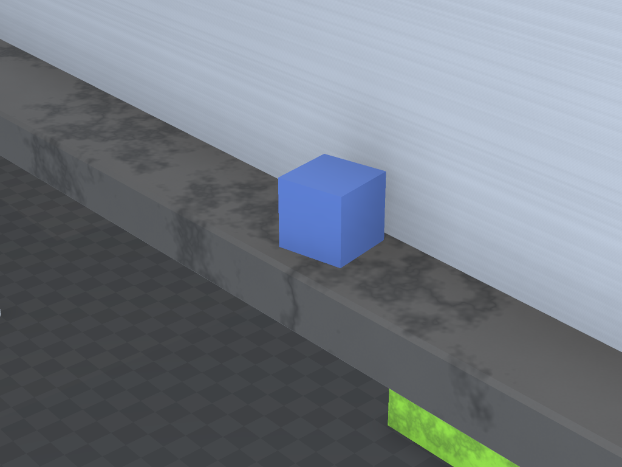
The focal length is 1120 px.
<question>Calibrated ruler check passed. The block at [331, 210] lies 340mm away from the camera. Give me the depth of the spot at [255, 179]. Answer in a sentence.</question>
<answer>It's 408mm away.</answer>
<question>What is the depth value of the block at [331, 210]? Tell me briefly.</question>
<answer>340mm.</answer>
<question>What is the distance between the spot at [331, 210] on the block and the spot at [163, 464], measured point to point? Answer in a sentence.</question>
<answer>It comes to 863mm.</answer>
